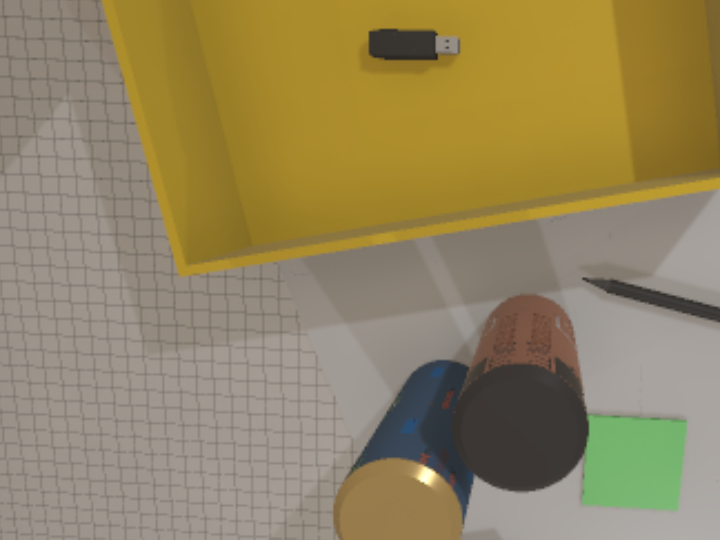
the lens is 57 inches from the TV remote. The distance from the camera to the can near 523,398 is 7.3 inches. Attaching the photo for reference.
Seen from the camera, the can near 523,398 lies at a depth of 7.3 inches.
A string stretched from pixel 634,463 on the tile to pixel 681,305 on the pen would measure 3.3 inches.
